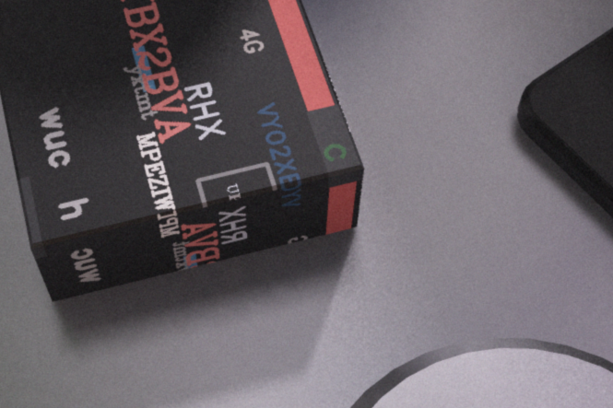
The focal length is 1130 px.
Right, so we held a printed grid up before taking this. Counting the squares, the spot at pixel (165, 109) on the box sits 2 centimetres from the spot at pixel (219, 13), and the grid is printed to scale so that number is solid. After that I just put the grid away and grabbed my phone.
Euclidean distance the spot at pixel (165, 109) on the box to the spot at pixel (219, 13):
2 centimetres.
